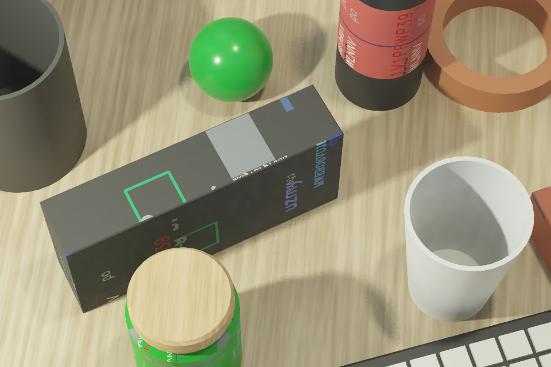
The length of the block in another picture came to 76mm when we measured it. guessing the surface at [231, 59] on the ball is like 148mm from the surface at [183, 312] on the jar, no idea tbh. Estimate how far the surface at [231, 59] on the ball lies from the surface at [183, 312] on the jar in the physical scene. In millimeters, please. approx. 203mm
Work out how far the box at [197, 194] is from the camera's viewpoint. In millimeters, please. approx. 790mm
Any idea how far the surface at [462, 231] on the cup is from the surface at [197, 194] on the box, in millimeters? approx. 174mm
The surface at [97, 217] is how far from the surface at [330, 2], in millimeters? approx. 272mm
